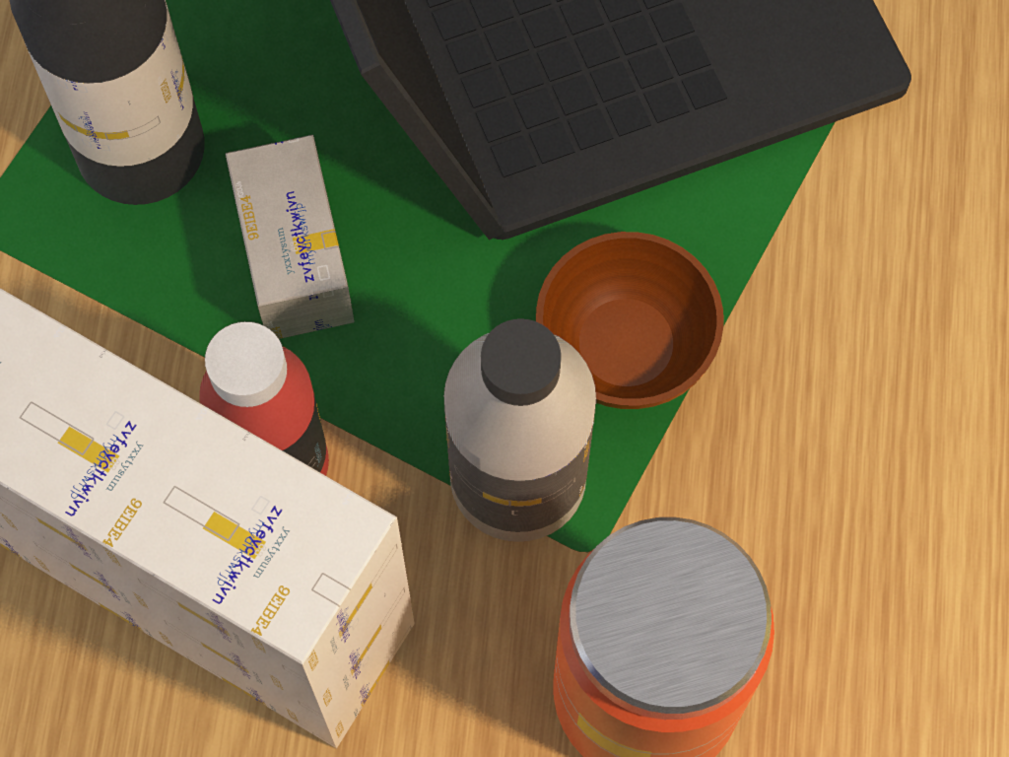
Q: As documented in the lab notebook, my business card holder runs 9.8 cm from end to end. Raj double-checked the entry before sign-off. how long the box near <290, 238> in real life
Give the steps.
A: Distance ≈ 91.8 cm
Edge pixels: (270, 144), (310, 331)
Size in pixels = √((310 − 270)² + (331 − 144)²) = 191 px
Focal length ≈ 2070 px
Physical size = distance × size in pixels ÷ focal length = 91.8 × 191 ÷ 2070 = 8.5 cm
